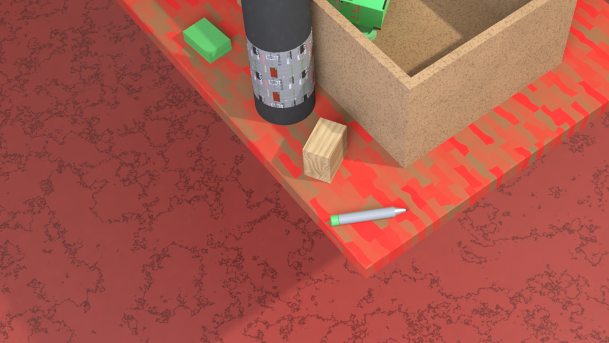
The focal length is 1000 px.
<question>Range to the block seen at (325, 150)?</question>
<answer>About 1.31 m.</answer>
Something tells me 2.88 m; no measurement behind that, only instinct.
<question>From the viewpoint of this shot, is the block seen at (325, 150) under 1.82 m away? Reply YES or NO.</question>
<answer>YES.</answer>
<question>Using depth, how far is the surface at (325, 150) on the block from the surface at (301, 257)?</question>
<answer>Looks like 0.74 m.</answer>
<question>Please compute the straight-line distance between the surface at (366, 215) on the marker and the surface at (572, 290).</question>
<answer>Approximately 0.8 m.</answer>
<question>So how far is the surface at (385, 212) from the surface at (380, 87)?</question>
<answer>About 0.16 m.</answer>
